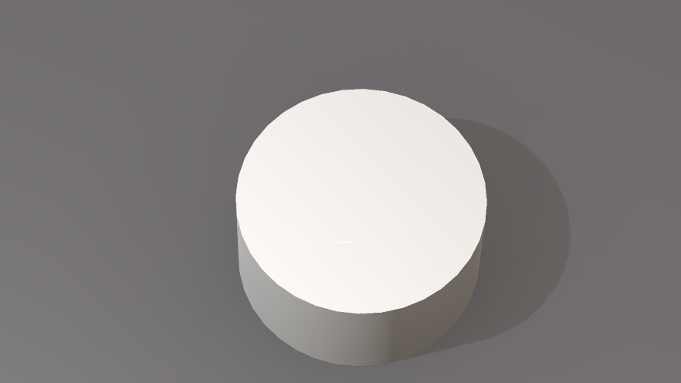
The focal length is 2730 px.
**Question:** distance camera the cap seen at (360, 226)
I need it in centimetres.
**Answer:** 56.8 cm

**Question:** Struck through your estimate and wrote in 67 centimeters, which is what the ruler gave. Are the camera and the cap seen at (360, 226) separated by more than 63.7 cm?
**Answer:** Yep

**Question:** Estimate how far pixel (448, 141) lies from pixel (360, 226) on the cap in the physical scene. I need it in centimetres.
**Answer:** 3.2 cm

